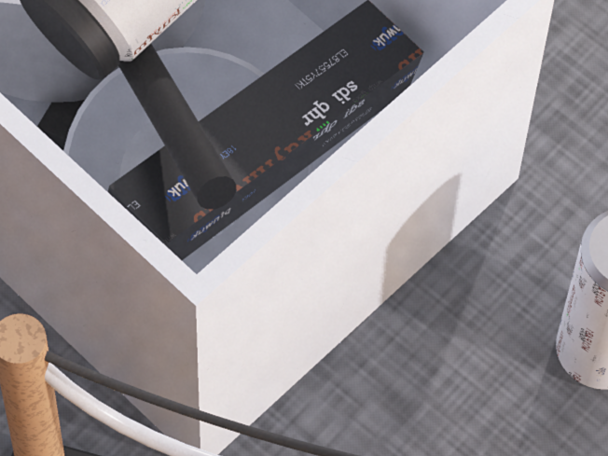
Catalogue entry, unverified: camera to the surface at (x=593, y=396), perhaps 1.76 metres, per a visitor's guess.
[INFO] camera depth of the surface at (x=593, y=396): 1.55 metres
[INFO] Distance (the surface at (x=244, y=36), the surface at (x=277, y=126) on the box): 0.18 metres
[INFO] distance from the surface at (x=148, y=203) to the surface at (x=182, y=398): 0.11 metres
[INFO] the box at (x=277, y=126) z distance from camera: 1.48 metres
